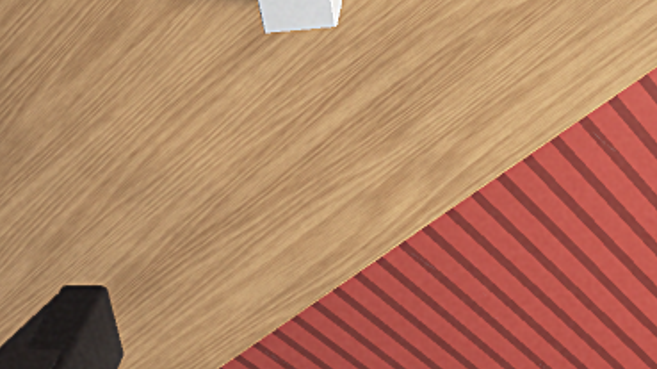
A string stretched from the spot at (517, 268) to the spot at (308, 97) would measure 91cm.
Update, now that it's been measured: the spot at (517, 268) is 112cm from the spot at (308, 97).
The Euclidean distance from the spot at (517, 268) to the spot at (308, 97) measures 112cm.
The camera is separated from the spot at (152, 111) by 46cm.
